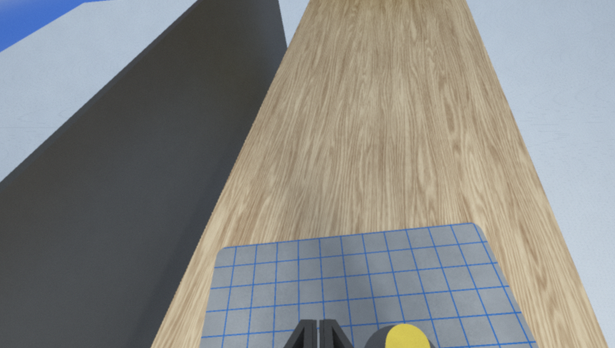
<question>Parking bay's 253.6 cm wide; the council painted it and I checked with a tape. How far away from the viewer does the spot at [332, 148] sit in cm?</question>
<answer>65.5 cm</answer>
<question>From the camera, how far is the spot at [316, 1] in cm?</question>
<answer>125.2 cm</answer>
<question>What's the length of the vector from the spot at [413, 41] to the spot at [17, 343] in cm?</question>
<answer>104.6 cm</answer>
